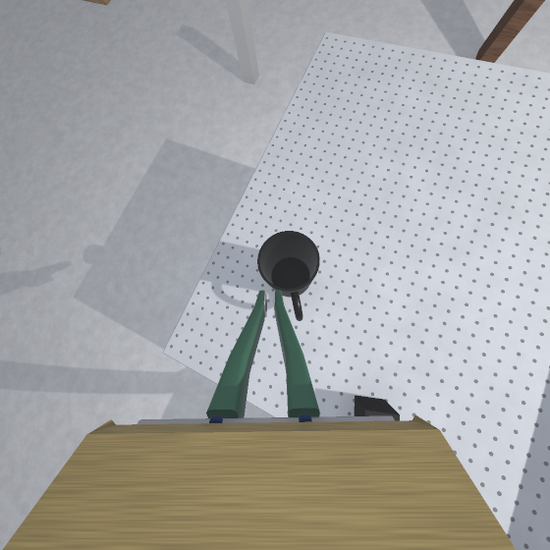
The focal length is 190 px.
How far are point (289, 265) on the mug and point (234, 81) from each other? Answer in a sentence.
The segment joining point (289, 265) on the mug and point (234, 81) has a length of 173.5 centimetres.
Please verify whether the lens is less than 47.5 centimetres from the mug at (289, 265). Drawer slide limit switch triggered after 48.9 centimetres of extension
Yes.
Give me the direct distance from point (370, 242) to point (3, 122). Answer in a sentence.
Taking depth into account, point (370, 242) and point (3, 122) are 290.6 centimetres apart.
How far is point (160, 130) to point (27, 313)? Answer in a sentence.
As the crow flies, point (160, 130) to point (27, 313) is 149.2 centimetres.
